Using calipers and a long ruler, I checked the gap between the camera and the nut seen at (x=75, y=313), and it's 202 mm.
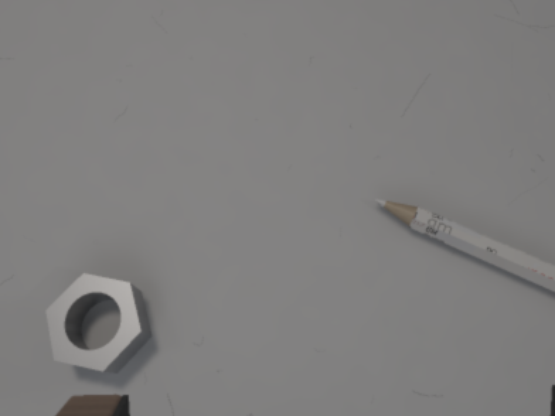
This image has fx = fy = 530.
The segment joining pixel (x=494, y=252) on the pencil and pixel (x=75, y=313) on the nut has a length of 162 mm.
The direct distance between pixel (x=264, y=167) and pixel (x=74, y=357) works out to 106 mm.
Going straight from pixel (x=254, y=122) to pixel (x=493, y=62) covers 115 mm.
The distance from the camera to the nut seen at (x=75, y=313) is 202 mm.
